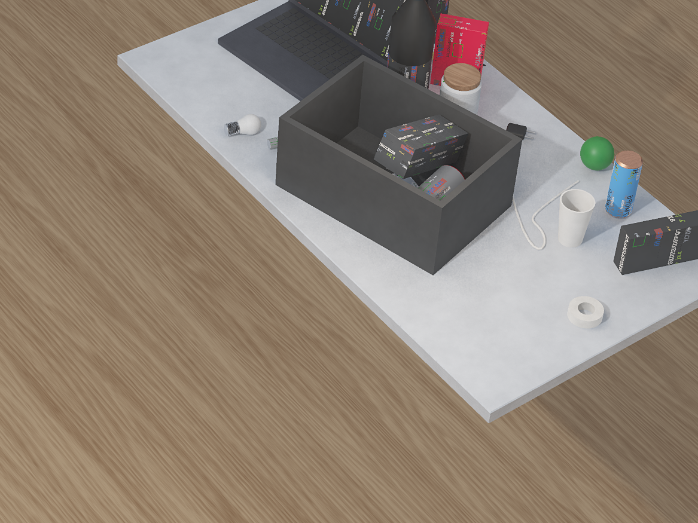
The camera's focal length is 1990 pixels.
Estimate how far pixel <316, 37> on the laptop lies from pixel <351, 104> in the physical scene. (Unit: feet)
1
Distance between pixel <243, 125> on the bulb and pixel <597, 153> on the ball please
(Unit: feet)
2.3
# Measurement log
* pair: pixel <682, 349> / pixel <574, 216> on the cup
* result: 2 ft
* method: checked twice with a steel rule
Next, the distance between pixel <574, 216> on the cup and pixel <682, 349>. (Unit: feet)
2
